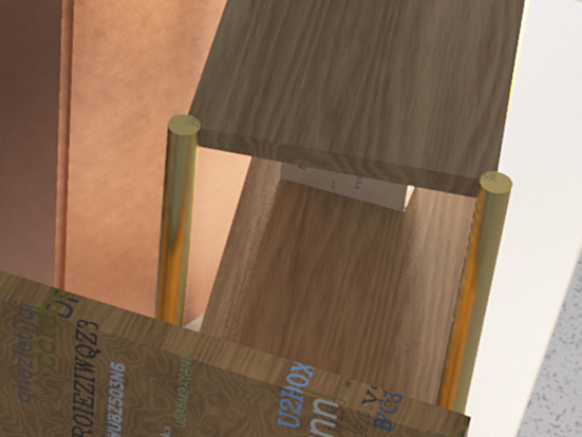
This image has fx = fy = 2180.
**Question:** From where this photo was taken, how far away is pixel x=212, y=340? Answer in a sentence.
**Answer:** I'd say 115.1 centimetres.

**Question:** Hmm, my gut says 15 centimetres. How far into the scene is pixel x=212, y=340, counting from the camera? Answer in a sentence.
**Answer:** The depth is 115.1 centimetres.

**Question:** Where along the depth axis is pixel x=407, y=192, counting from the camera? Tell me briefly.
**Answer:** Estimated at 146.9 centimetres.

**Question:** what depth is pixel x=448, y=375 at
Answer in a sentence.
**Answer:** The depth is 118.5 centimetres.

